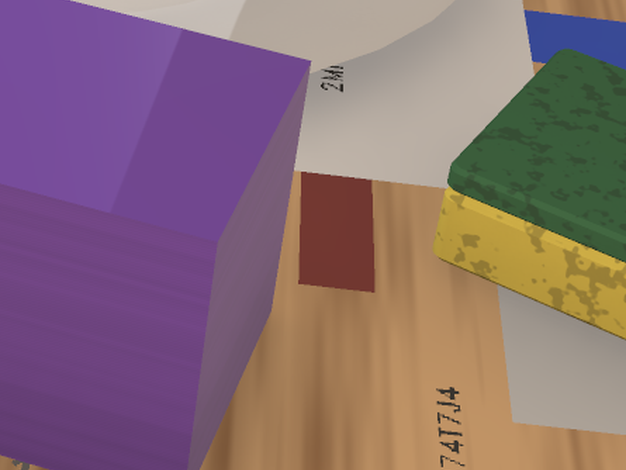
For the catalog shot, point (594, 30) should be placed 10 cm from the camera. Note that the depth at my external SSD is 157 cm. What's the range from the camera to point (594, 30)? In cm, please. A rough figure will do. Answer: 49 cm
